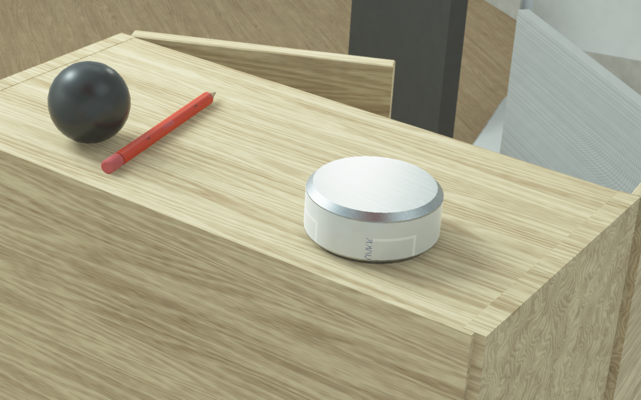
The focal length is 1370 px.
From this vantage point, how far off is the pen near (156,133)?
around 952 mm

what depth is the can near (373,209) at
around 810 mm

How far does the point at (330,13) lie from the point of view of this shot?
around 5691 mm

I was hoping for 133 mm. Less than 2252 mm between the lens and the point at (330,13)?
no

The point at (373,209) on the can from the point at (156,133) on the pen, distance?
around 210 mm

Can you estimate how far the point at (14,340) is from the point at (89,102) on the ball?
around 202 mm

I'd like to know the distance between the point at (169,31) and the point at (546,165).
around 3299 mm

